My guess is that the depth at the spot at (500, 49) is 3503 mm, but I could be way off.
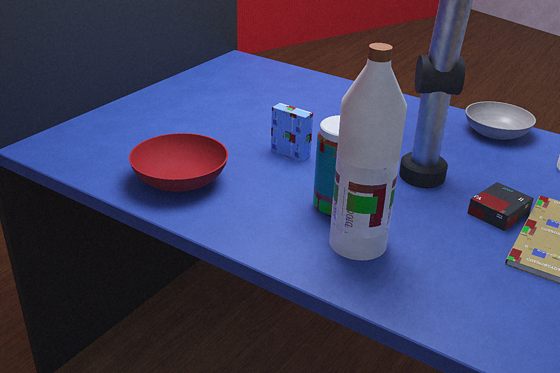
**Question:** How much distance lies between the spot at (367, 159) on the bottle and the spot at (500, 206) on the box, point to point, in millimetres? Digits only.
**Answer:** 301

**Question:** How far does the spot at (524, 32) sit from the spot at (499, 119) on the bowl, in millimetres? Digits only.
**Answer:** 3009

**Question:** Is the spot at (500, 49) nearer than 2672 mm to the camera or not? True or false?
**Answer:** false

